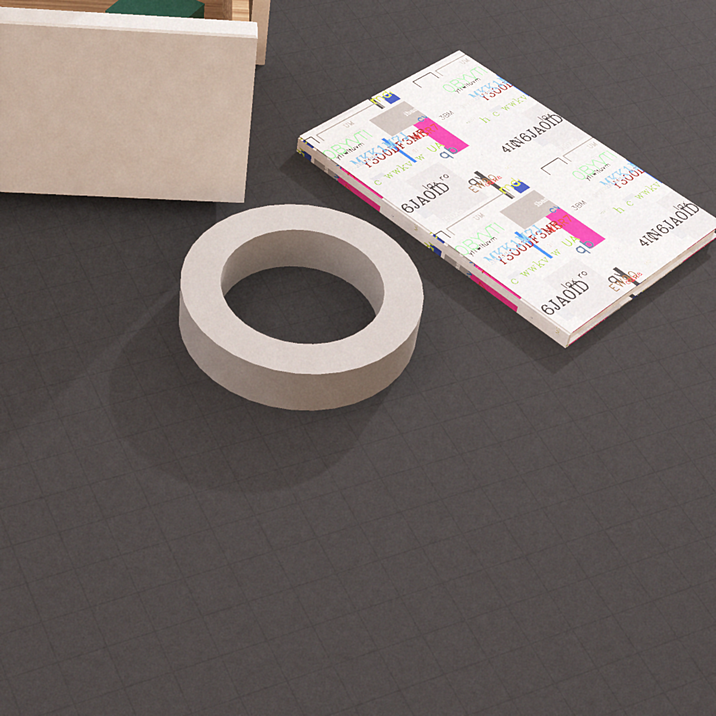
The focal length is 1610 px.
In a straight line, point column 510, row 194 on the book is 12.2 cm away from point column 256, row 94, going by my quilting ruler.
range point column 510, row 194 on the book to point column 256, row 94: 12.2 cm
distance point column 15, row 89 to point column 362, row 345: 15.7 cm
